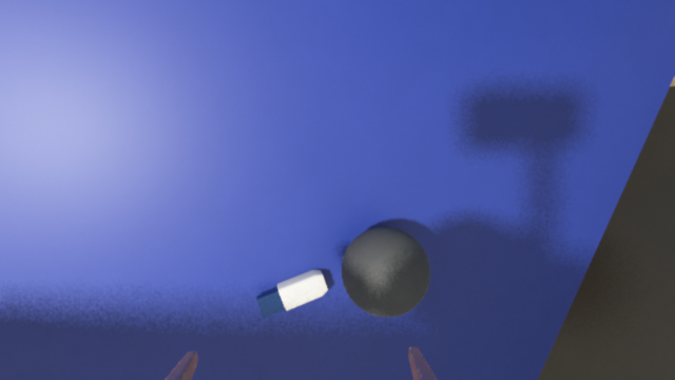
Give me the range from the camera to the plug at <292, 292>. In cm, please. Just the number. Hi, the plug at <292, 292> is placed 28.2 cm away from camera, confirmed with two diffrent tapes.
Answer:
28.2
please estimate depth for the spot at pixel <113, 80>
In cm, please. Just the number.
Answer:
24.2
